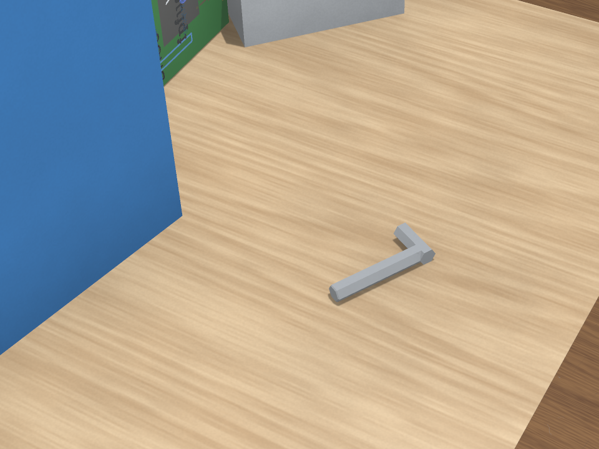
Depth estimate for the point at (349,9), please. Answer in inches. 18.7 inches
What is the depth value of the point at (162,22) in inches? 17.3 inches
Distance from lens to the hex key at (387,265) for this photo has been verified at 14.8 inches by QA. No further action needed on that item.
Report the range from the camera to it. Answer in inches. 14.8 inches
